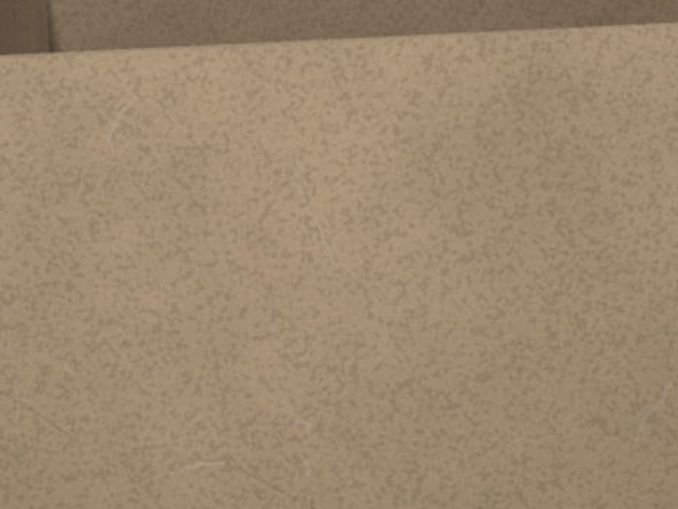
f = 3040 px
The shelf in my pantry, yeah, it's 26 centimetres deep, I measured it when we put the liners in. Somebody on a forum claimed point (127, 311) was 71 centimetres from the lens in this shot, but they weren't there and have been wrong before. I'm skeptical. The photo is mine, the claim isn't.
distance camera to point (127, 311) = 54 centimetres
